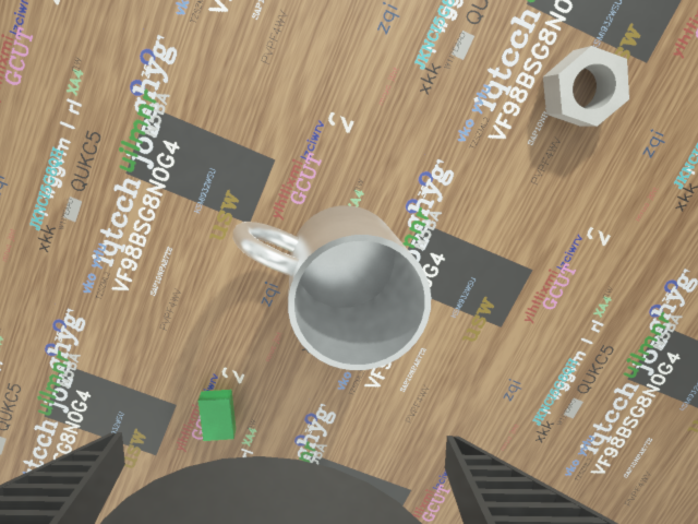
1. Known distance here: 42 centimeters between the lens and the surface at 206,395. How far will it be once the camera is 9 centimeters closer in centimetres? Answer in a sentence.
It works out to 33 centimeters.
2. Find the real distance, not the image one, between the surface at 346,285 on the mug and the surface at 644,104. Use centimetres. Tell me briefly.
Straight line: 25.1 centimeters.
